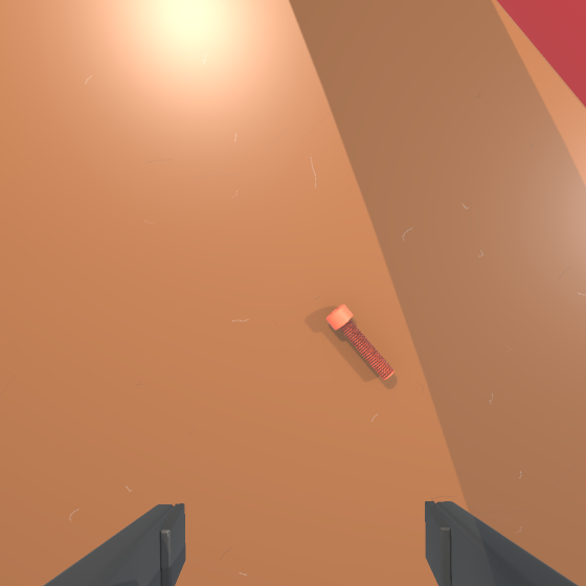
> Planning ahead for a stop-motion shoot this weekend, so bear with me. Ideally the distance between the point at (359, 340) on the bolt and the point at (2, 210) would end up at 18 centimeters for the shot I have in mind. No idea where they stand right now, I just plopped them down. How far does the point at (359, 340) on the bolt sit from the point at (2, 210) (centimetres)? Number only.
20
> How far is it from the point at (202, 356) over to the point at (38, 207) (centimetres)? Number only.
11.7
